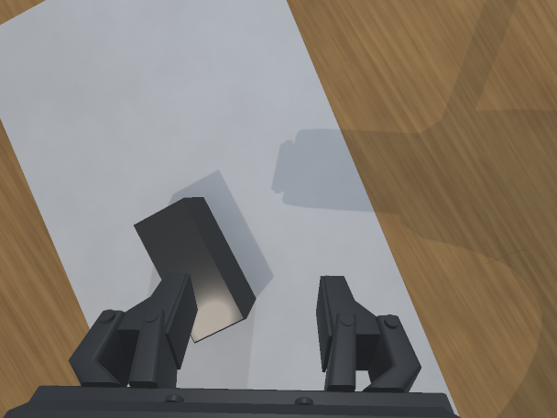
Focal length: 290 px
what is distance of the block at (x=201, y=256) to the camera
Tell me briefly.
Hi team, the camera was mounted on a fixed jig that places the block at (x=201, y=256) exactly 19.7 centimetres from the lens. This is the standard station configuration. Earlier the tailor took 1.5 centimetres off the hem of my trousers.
The block at (x=201, y=256) is at a depth of 19.7 centimetres.
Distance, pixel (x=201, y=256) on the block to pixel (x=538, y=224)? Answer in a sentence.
The vector from pixel (x=201, y=256) on the block to pixel (x=538, y=224) has a length of 24.5 centimetres.
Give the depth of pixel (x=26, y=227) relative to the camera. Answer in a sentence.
Seen from the camera, pixel (x=26, y=227) lies at a depth of 25.4 centimetres.
